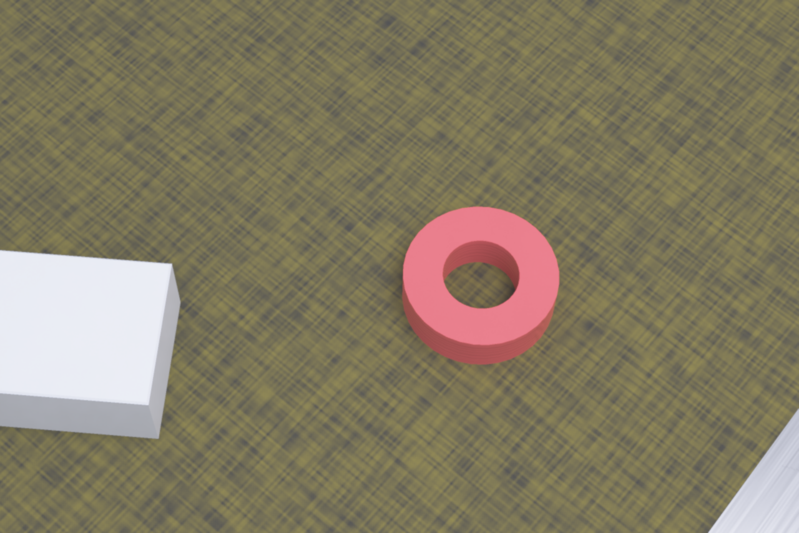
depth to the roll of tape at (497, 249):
686 millimetres
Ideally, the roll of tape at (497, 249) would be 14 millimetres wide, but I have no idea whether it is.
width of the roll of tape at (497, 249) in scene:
64 millimetres
